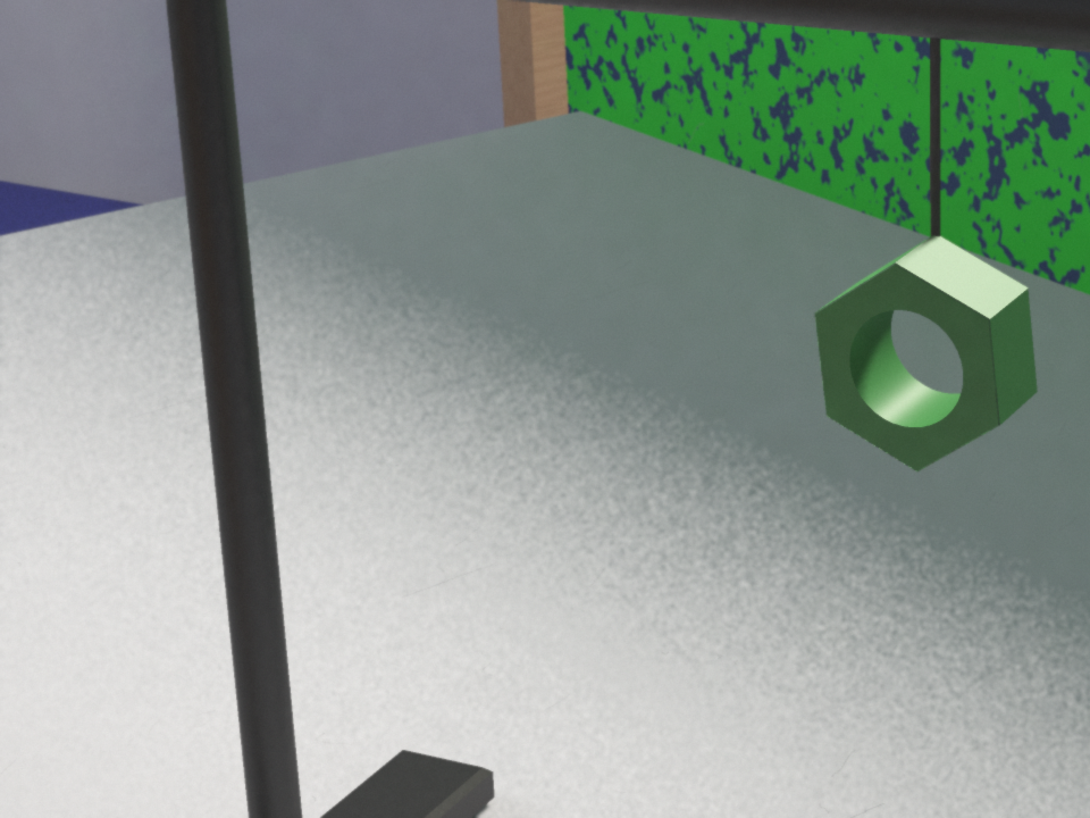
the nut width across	5 cm.
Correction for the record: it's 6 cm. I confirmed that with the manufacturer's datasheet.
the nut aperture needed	6 cm.
